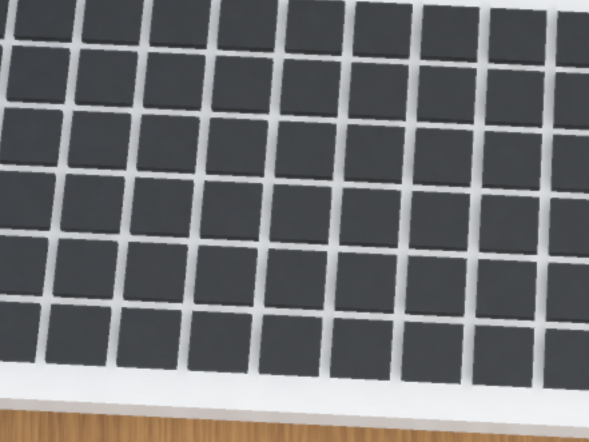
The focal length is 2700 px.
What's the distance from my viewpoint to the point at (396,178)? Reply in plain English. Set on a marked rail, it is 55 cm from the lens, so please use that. Relative to the camera, the point at (396,178) sits at a depth of 55 cm.
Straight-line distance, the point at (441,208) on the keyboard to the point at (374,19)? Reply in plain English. The distance from the point at (441,208) on the keyboard to the point at (374,19) is 4.5 cm.
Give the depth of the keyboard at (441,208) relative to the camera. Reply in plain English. The distance between the lens and the keyboard at (441,208) is 54.7 cm.
